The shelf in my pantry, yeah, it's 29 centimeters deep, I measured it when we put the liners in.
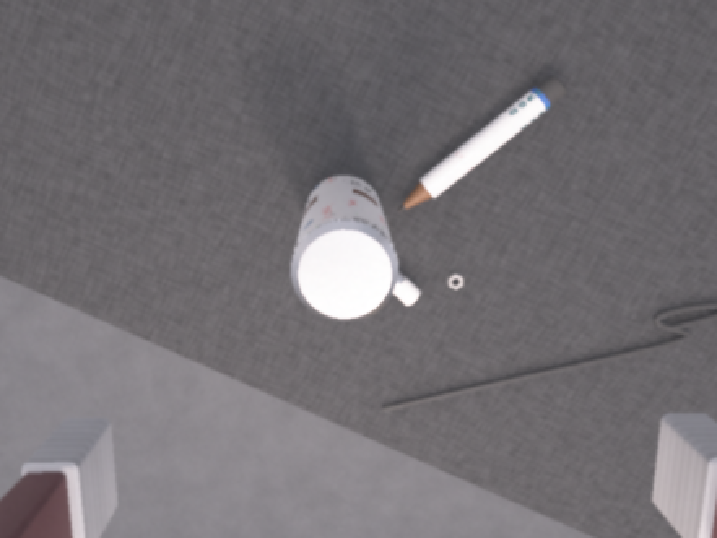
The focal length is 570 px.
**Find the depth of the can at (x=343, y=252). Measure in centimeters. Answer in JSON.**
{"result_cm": 27.3}

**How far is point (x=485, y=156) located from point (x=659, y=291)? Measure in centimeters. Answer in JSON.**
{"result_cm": 17.3}

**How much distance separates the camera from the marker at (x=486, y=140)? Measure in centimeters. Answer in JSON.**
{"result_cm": 37.4}

